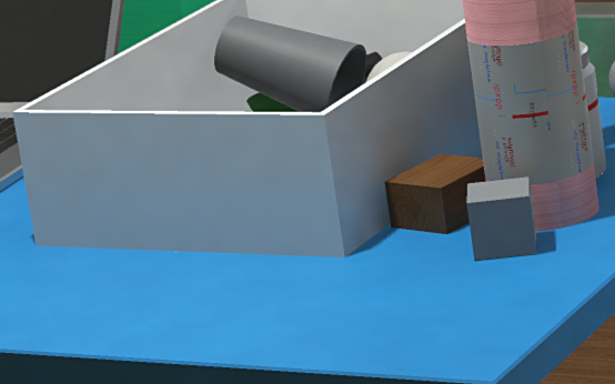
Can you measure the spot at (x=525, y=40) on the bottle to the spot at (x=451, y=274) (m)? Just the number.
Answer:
0.19
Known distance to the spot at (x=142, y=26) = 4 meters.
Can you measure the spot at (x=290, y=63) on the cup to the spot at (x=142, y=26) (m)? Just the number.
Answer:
1.66
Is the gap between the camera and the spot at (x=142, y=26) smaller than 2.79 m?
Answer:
No.
